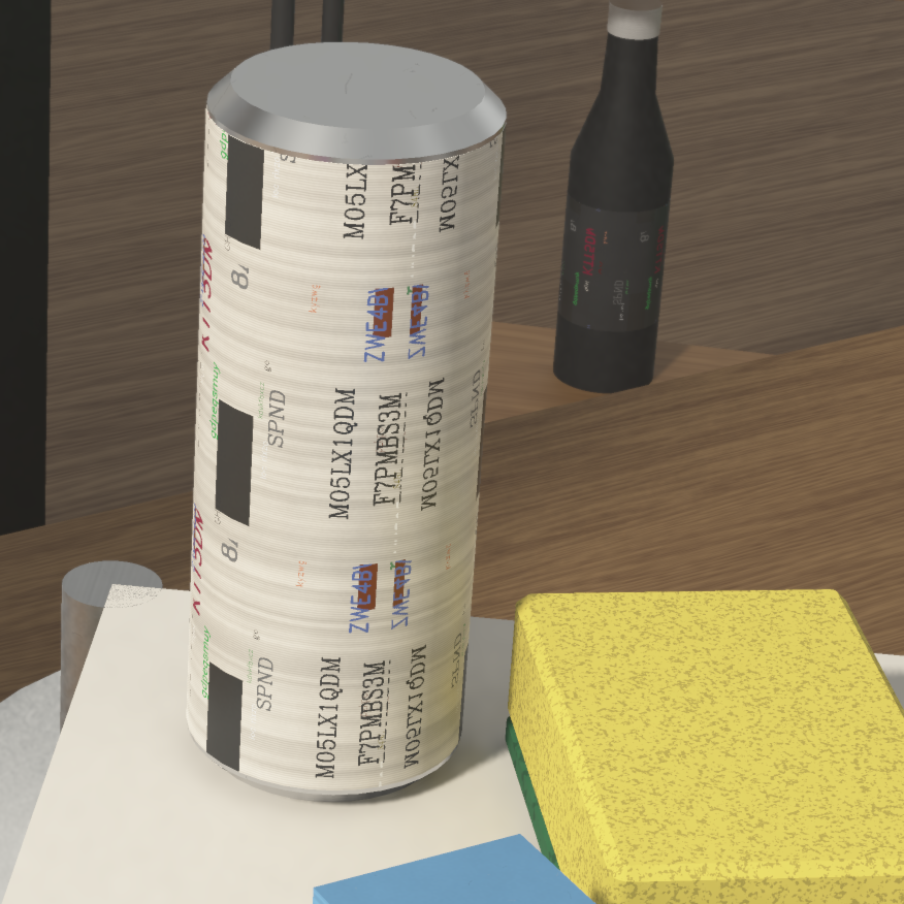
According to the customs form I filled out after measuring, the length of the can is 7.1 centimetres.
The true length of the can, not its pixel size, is 7.1 centimetres.
